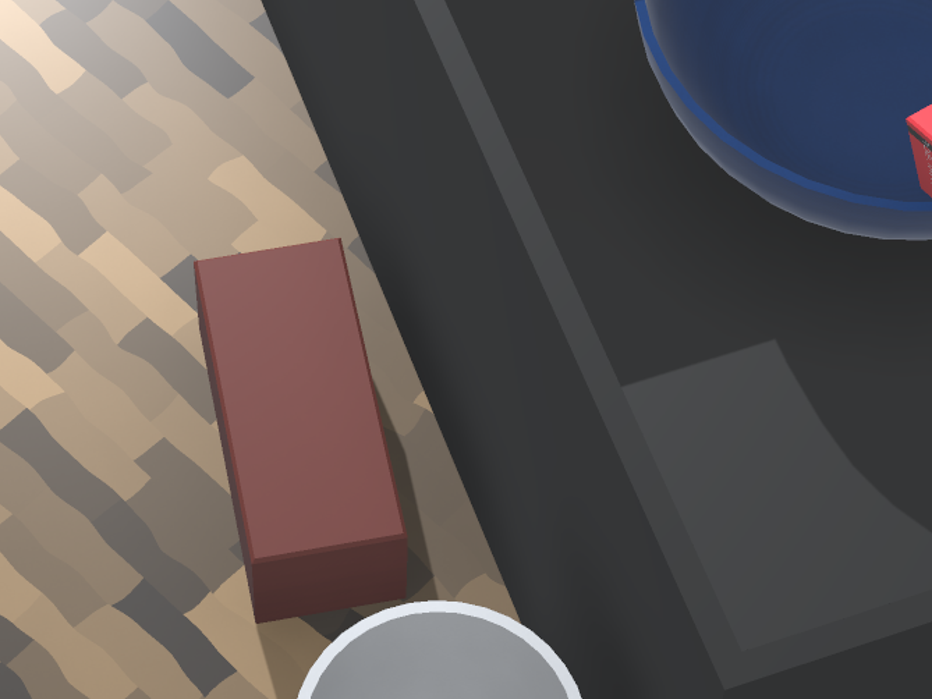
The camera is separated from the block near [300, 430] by 86.1 cm.
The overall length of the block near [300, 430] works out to 10.4 cm.
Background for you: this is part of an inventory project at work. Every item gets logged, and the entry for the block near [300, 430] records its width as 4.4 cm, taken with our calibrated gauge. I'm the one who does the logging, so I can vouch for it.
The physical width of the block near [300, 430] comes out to 4.4 cm.
